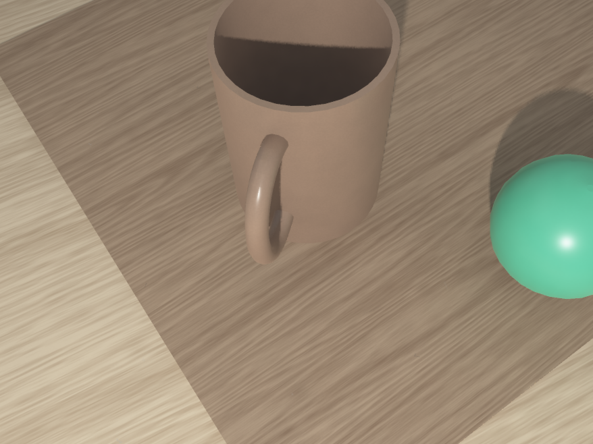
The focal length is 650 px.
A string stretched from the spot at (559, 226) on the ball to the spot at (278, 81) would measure 0.155 meters.
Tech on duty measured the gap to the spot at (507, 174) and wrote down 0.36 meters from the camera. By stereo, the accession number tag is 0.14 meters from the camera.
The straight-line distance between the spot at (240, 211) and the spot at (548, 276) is 0.16 meters.
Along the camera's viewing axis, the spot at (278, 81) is 0.341 meters out.
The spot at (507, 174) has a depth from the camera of 0.36 meters.
